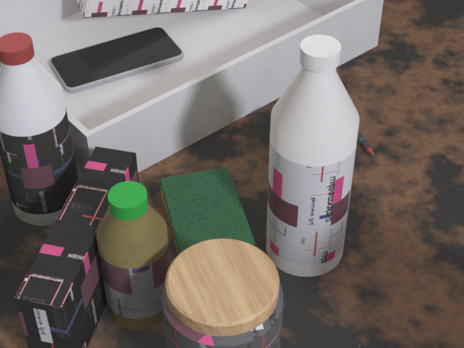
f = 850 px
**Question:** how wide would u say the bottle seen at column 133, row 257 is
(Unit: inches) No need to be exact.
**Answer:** 2 inches

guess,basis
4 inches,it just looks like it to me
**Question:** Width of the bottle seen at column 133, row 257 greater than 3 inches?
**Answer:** no

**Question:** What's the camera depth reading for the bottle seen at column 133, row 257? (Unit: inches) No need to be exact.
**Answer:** 26 inches

